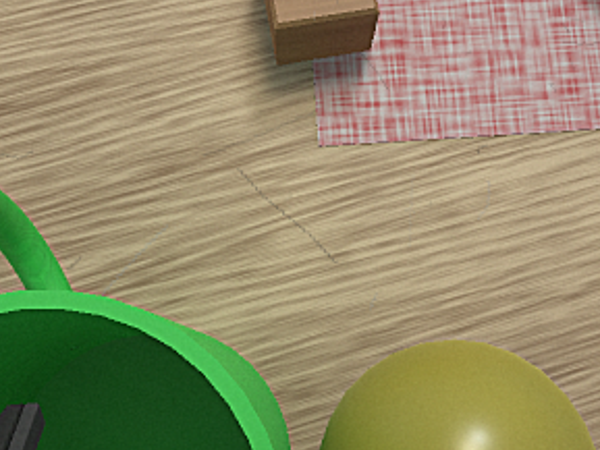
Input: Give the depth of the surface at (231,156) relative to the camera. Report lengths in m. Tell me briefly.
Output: It's roughly 0.241 meters from the lens.
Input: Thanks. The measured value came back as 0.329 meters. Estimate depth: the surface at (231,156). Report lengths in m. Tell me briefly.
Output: I'll go with the given 0.329 meters.
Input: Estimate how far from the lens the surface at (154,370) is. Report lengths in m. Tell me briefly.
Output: It's 0.309 meters away.
